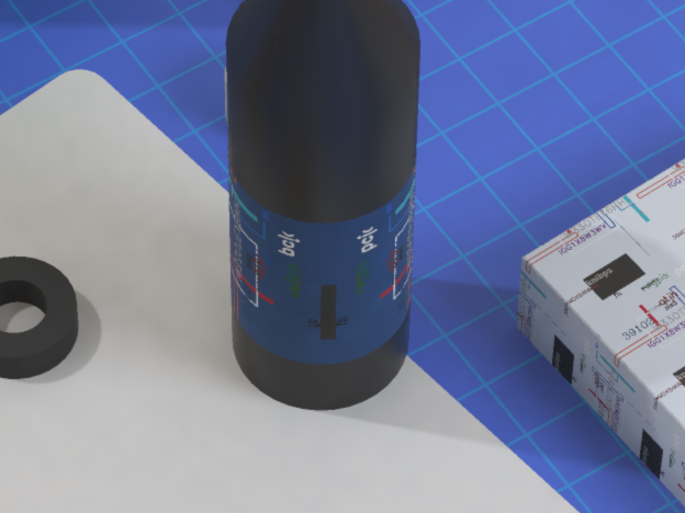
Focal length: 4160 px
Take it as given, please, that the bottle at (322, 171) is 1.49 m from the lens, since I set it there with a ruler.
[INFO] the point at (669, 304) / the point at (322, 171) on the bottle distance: 0.17 m
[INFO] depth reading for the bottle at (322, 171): 1.49 m
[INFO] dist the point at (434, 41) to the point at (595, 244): 0.16 m
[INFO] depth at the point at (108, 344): 1.63 m
